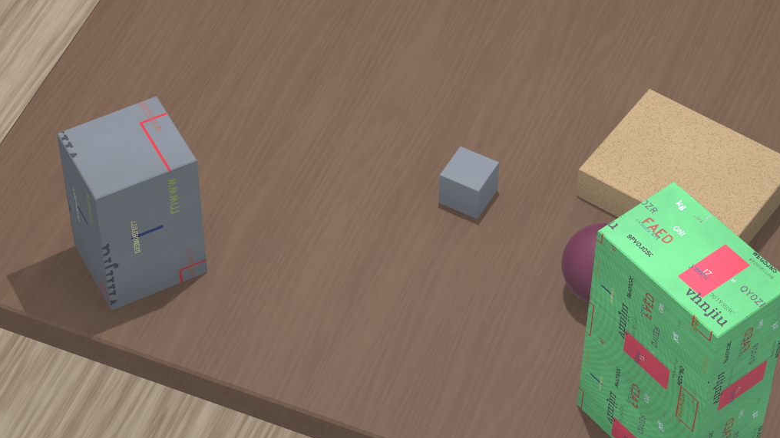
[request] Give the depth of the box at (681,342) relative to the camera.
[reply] 1.36 m
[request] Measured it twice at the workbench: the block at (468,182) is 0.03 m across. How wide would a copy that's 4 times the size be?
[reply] 0.12 m
